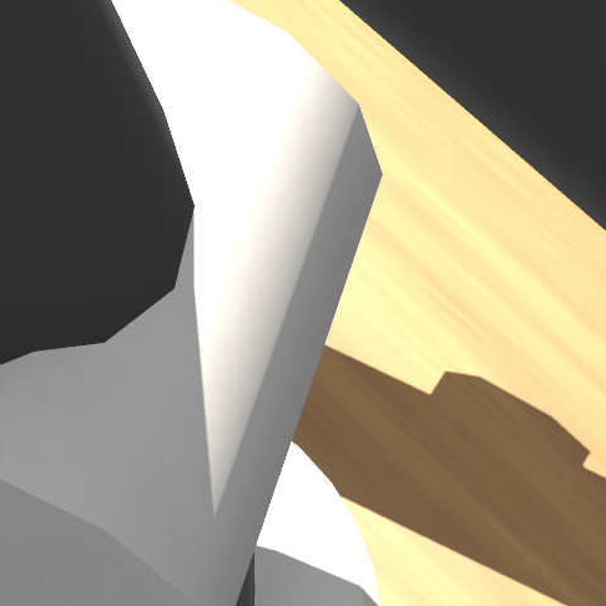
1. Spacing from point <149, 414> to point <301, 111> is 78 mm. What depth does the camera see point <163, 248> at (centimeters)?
67
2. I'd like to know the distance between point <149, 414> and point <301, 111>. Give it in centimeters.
7.8
